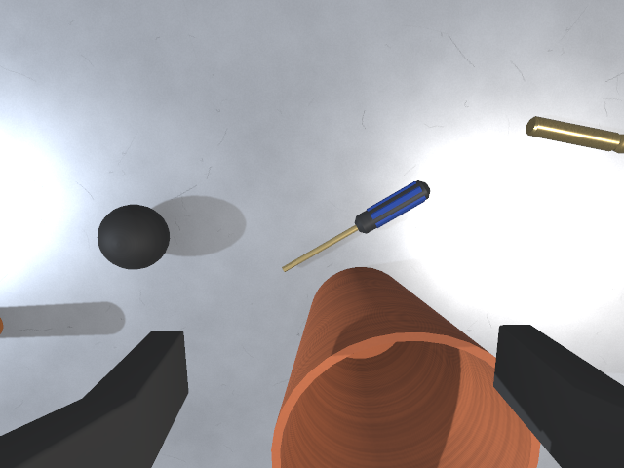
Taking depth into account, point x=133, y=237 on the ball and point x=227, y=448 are 165 millimetres apart.
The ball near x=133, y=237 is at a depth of 190 millimetres.
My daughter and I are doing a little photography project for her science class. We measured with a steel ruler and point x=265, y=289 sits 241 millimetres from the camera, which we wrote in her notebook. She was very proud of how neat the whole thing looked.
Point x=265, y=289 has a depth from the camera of 241 millimetres.
